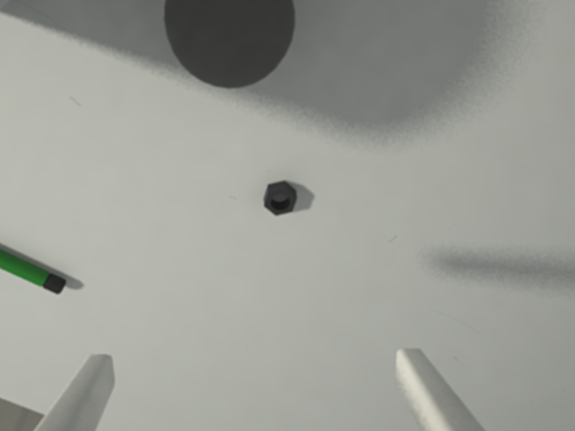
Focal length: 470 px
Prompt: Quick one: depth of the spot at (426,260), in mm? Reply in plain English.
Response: The spot at (426,260) sits about 235 mm away.

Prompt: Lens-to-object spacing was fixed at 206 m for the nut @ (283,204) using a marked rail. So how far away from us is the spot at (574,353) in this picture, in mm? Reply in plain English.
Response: I'd estimate 285 mm.

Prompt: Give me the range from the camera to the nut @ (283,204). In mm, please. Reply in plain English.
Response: About 206 mm, going by the photo. Is 206 m a typo?

